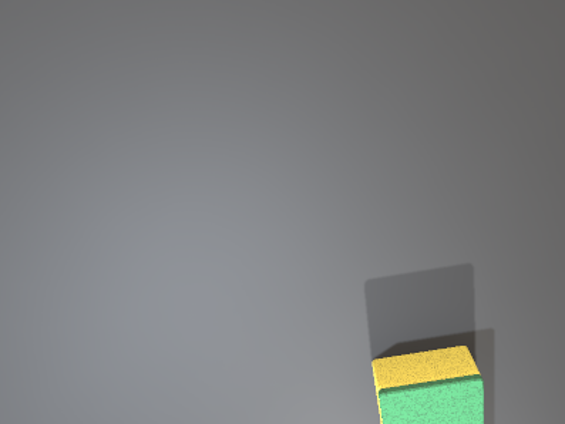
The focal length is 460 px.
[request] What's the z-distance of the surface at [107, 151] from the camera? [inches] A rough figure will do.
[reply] 11 inches
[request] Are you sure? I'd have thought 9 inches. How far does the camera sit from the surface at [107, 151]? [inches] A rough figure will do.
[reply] 11 inches
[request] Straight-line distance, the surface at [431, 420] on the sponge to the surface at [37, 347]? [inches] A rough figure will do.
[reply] 12 inches
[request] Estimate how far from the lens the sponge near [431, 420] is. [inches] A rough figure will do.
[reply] 13 inches
